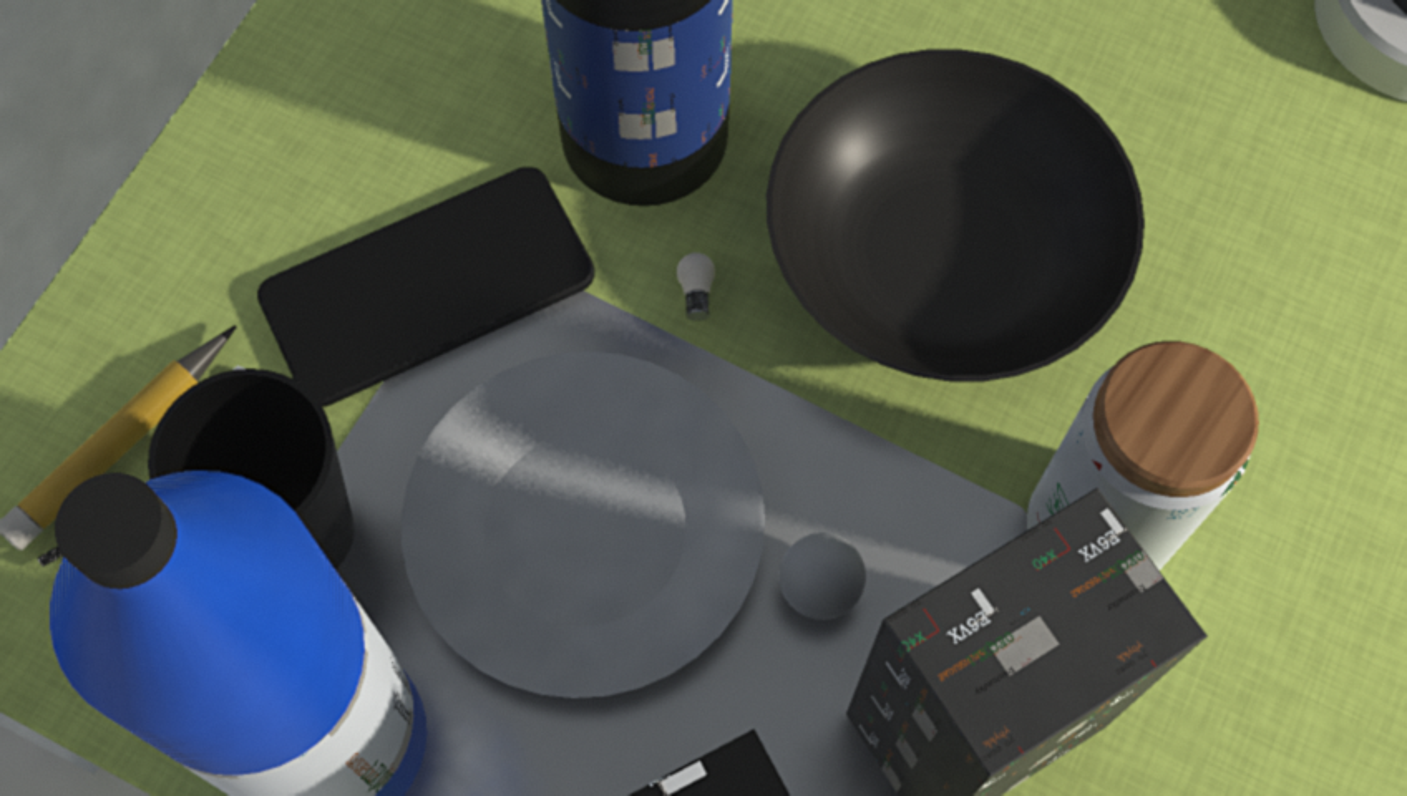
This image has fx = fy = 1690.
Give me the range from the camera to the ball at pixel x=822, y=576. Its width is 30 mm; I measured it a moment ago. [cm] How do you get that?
Real size = 3.0 cm (your figure)
Opposite edges: (780, 576), (865, 576)
Size in pixels = 865 - 780 = 85 px
Depth = focal length * real size / size in pixels = 1690 * 3.0 / 85 = 59.6 cm
